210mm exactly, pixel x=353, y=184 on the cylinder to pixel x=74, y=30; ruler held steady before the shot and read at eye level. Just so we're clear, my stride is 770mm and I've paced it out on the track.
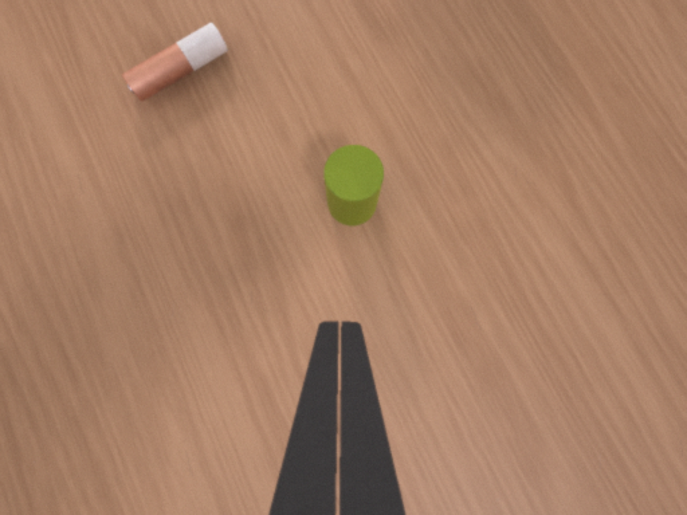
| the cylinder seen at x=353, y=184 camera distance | 188mm. |
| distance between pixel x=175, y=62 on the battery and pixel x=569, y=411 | 283mm. |
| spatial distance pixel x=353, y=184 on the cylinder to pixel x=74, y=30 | 210mm. |
